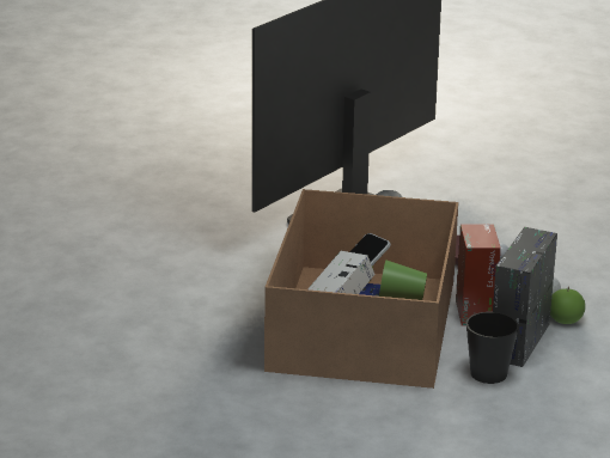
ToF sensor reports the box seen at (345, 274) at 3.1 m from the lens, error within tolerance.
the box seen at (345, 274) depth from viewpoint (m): 3.1
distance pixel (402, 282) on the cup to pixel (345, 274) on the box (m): 0.11
